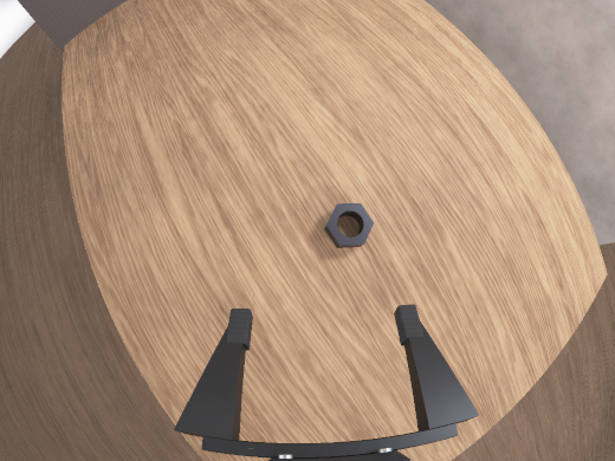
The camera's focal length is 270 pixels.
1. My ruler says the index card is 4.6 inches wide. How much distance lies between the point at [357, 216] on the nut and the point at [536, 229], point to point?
About 10 inches
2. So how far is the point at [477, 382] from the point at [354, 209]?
About 9.7 inches
